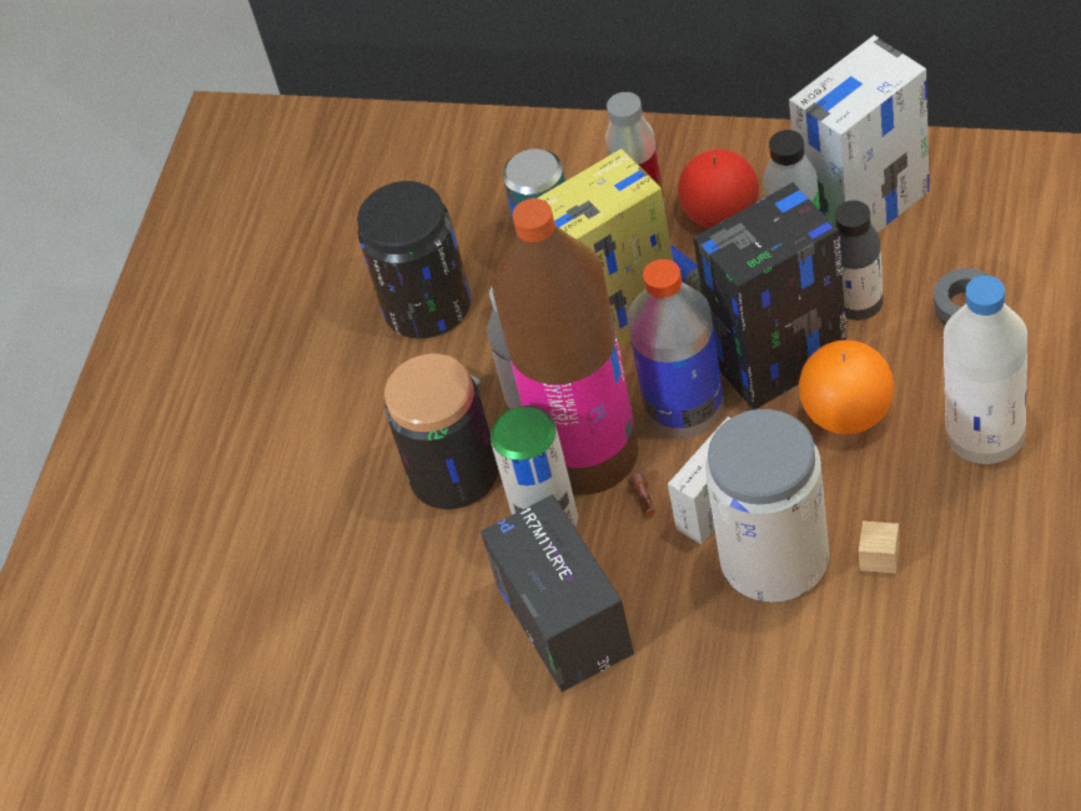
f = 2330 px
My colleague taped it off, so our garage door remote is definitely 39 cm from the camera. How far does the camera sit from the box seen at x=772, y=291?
about 190 cm
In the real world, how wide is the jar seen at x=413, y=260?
about 8 cm
